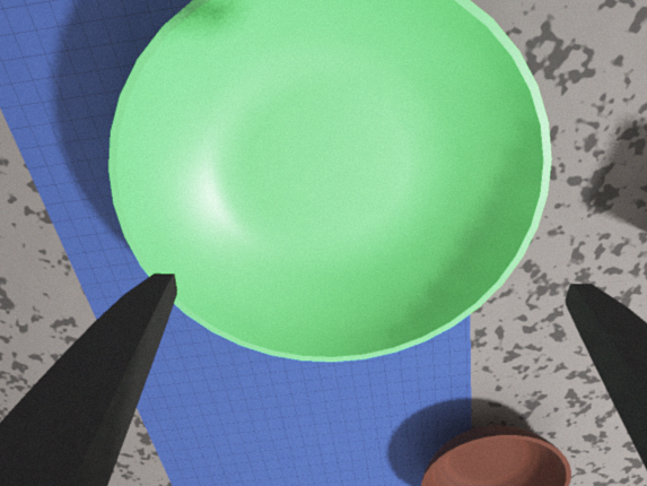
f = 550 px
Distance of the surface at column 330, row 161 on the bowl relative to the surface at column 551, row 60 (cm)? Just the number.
10.6
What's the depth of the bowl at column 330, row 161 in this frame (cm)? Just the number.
25.7
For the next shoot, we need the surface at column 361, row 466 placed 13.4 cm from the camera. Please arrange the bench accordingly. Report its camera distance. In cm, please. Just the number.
37.5
